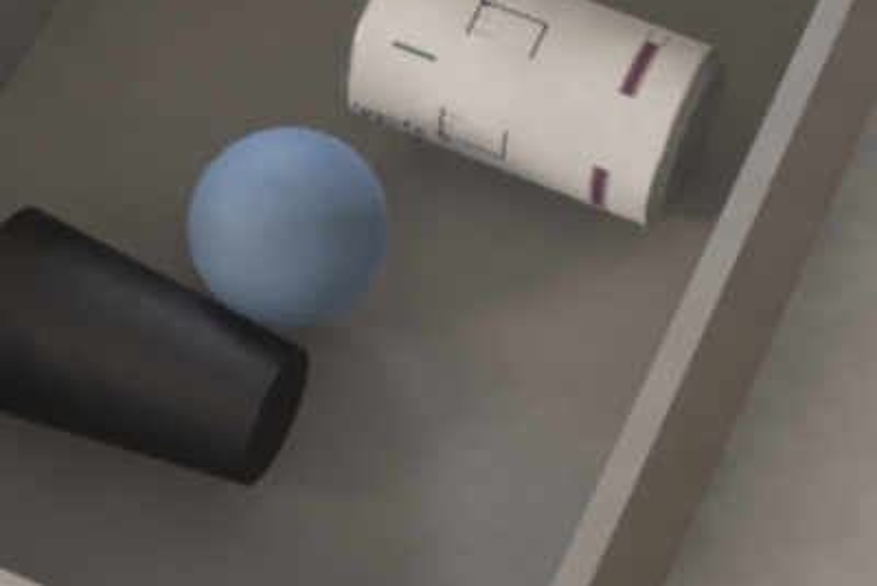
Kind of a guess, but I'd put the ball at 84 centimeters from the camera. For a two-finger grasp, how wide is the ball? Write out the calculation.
Depth ≈ 95.3 cm
Opposite edges: (189, 227), (389, 227)
Apparent size = 389 - 189 = 200 px
Focal length ≈ 2900 px
Real size = depth × apparent size / focal length = 95.3 × 200 / 2900 = 6.6 cm
